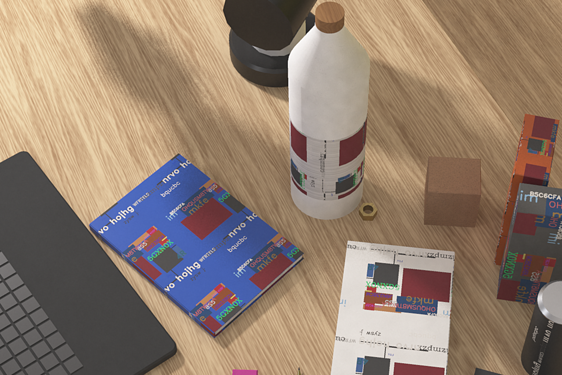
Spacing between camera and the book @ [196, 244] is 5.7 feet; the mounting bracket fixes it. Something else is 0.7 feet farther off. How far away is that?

6.4 feet.

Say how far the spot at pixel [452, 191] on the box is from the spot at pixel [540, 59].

4.6 feet.

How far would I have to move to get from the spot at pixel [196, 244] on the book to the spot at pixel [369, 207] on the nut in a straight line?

0.8 feet.

